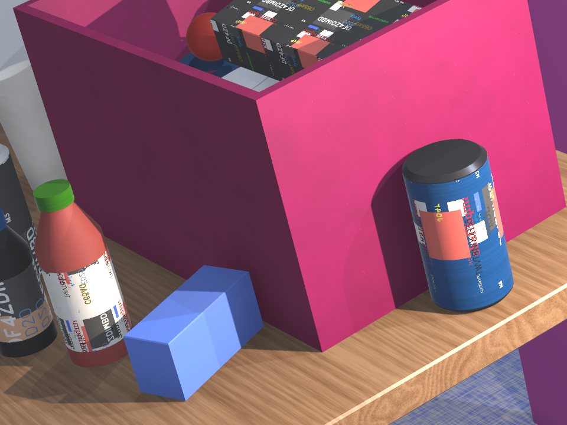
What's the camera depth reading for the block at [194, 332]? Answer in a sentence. Along the camera's viewing axis, the block at [194, 332] is 4.9 feet out.
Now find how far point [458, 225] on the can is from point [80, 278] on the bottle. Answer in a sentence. Going straight from point [80, 278] on the bottle to point [458, 225] on the can covers 1 foot.
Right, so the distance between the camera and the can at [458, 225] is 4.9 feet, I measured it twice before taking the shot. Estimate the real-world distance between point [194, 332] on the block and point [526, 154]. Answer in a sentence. In the real scene, point [194, 332] on the block and point [526, 154] are separated by 1 foot, point to point.
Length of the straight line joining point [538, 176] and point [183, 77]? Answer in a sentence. The segment joining point [538, 176] and point [183, 77] has a length of 1 foot.
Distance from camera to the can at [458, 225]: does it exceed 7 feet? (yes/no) no
